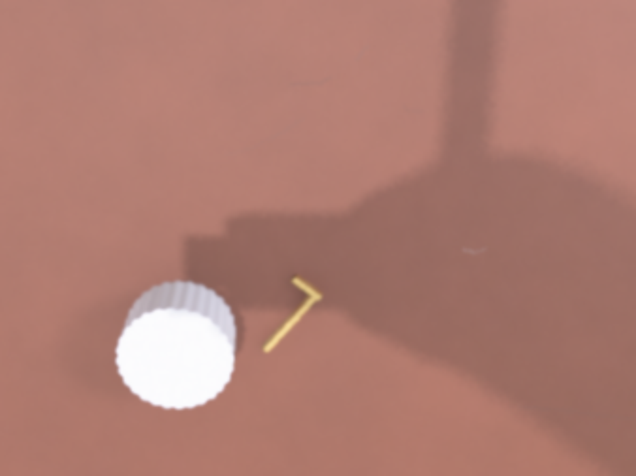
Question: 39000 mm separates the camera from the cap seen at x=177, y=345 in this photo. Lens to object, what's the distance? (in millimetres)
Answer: 39000 mm can't be right. It looks like about 271 mm.

